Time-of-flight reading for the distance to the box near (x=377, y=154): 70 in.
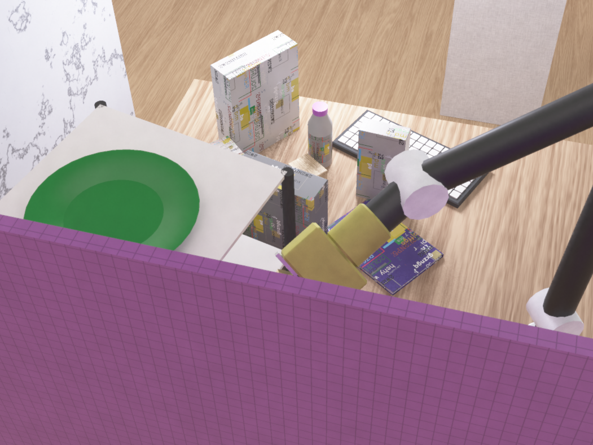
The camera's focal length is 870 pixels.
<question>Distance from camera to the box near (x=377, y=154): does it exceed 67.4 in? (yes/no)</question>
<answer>yes</answer>
